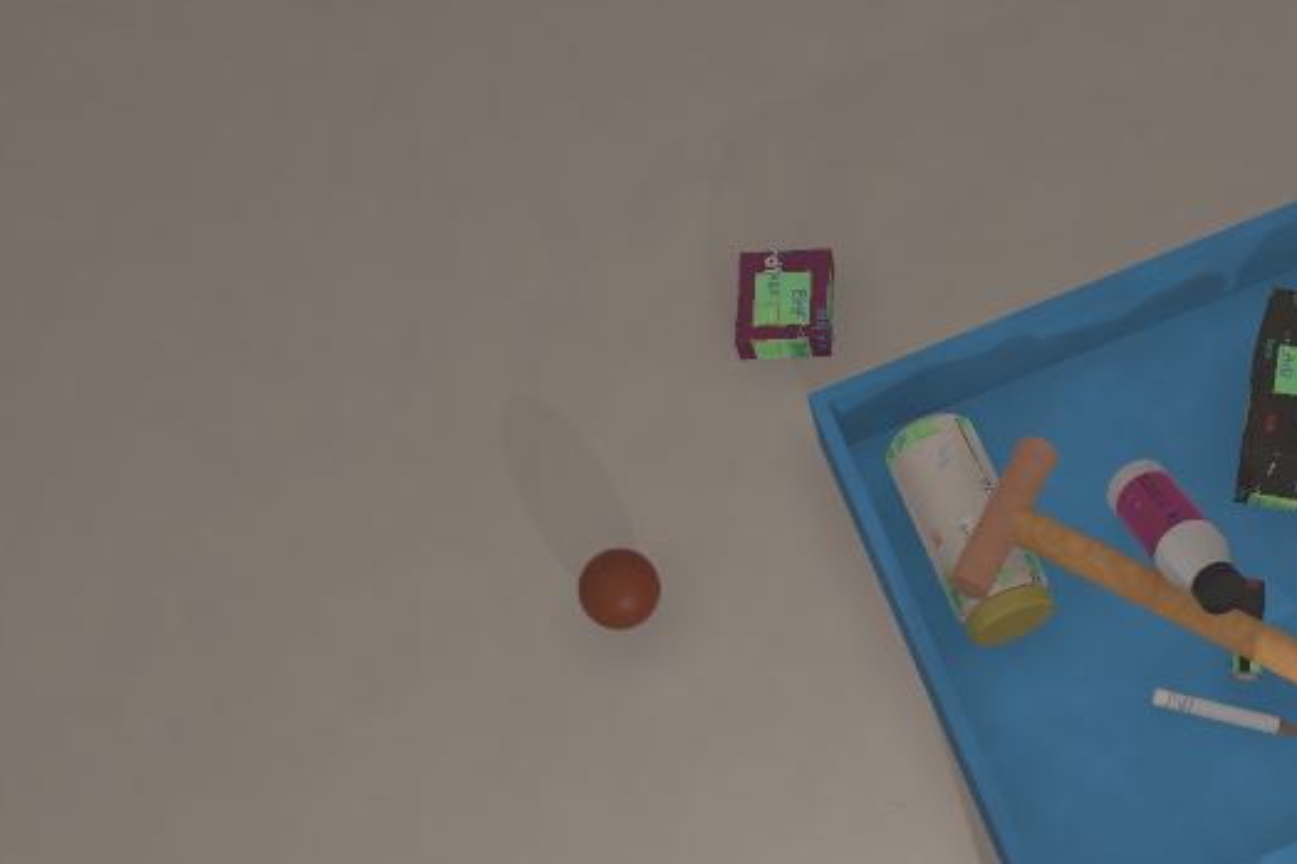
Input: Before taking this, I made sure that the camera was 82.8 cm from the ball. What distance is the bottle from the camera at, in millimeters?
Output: 754 mm
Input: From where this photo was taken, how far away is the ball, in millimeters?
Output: 828 mm
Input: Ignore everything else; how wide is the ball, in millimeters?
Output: 47 mm
